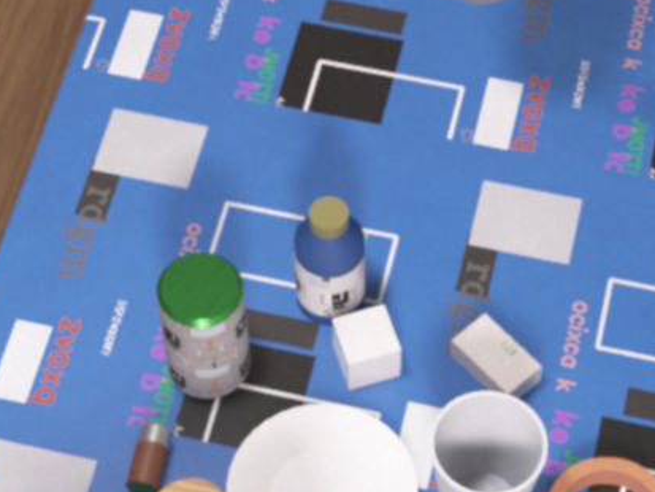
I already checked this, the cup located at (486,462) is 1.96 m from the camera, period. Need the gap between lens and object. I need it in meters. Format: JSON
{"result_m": 1.96}
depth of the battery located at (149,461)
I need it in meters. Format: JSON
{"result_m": 1.95}
